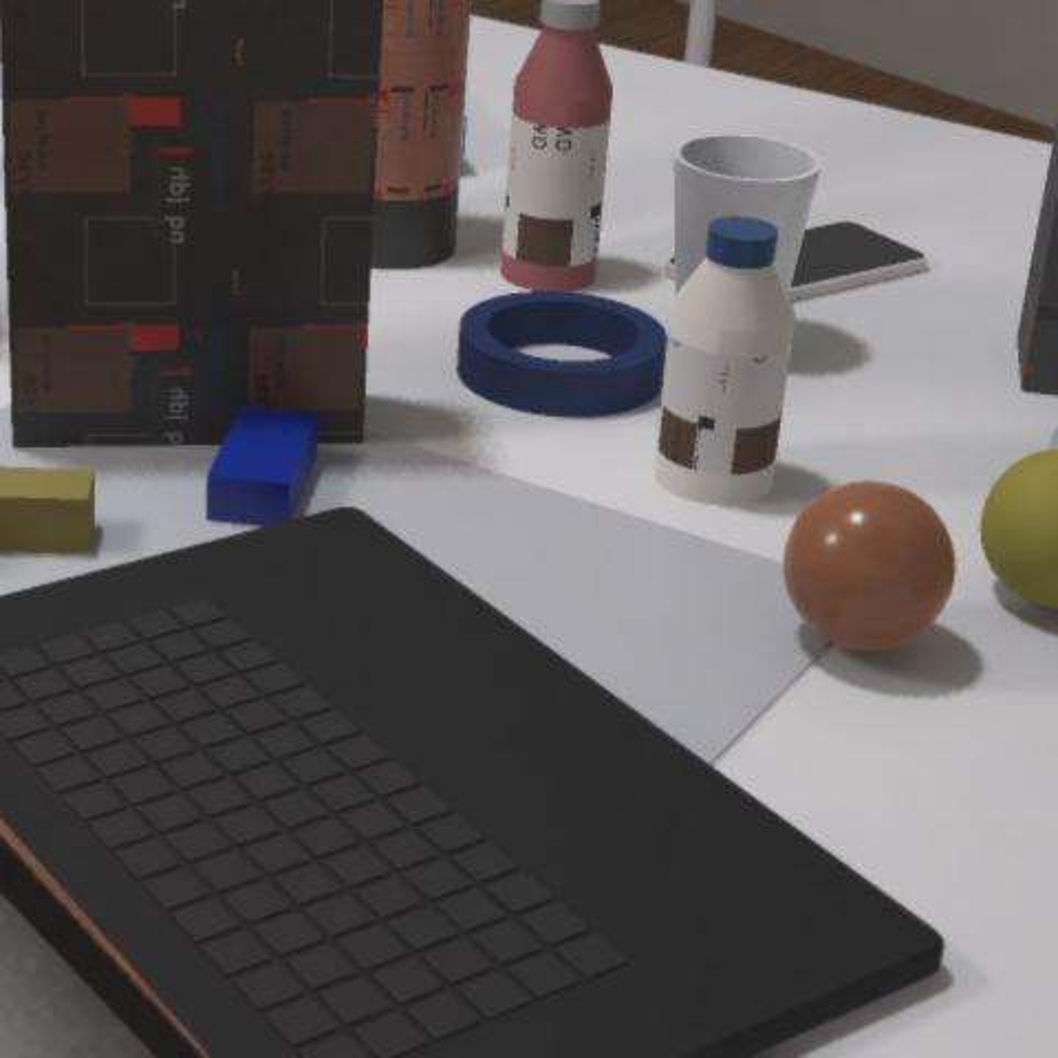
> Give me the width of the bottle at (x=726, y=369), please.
5.3 cm
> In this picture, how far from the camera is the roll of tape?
111.1 cm
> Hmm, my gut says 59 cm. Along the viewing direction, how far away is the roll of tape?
111.1 cm
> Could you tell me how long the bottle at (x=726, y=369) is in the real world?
12.7 cm
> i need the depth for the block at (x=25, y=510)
96.6 cm
